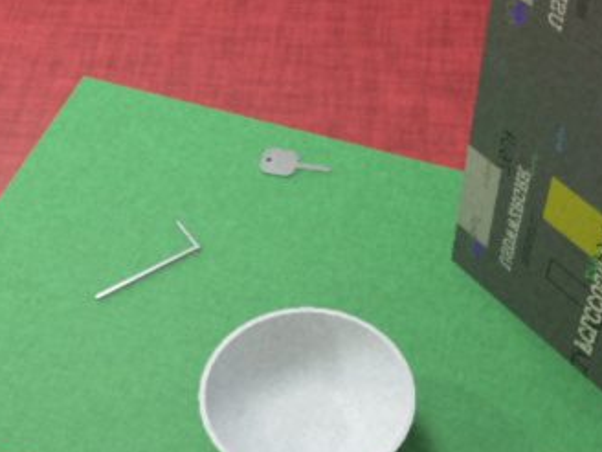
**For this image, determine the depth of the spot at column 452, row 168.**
92 centimeters

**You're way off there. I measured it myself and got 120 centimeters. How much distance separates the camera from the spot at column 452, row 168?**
120 centimeters

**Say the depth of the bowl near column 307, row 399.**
101 centimeters

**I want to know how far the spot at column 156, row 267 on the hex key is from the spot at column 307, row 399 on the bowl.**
20 centimeters

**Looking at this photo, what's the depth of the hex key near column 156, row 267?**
111 centimeters

